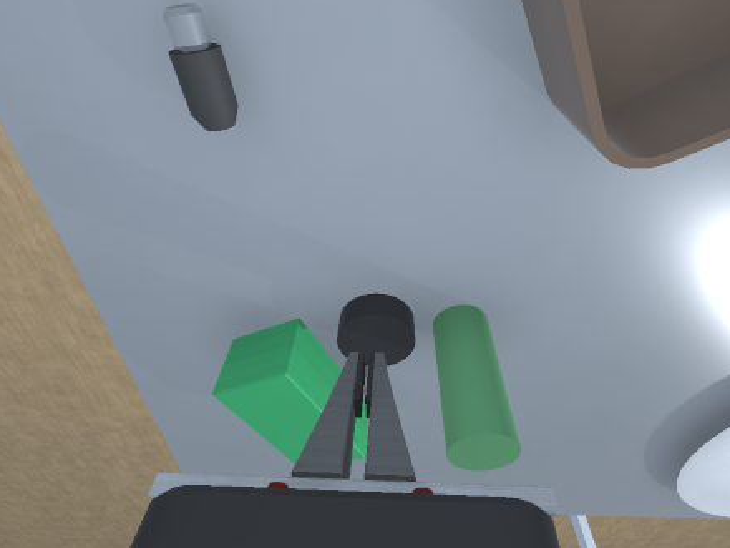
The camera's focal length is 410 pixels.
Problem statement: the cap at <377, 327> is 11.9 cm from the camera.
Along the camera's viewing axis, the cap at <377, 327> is 11.9 cm out.
